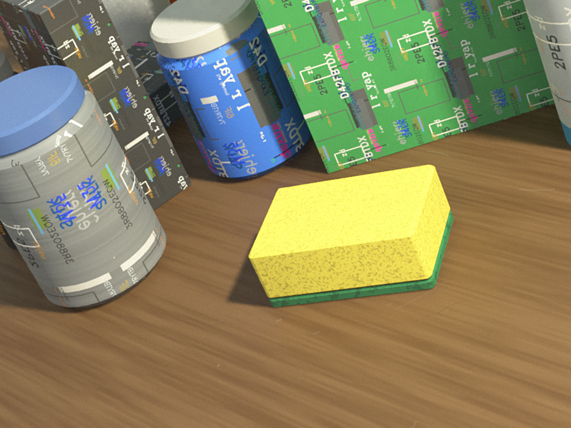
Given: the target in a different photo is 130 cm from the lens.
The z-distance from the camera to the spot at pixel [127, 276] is 82 cm.
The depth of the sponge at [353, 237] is 72 cm.
